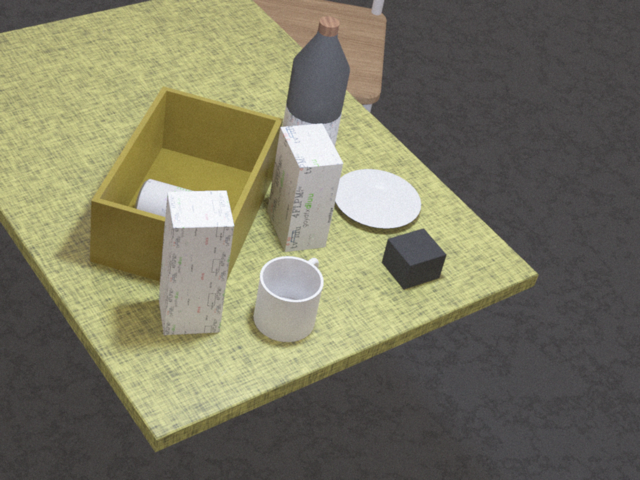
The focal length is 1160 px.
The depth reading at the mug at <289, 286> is 6ft.
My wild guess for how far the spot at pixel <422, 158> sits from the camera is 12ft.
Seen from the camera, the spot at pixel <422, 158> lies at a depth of 11ft.
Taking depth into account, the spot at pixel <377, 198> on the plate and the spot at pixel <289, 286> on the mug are 1ft apart.
